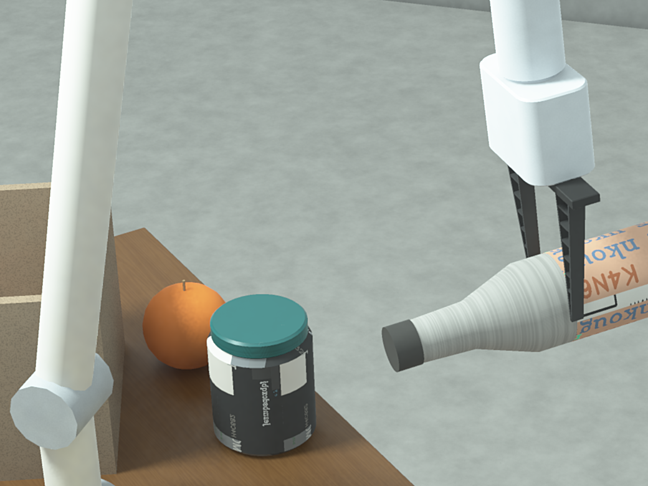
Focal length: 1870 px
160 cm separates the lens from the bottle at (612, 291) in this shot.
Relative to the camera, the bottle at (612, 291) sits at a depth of 160 cm.
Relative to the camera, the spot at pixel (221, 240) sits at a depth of 498 cm.
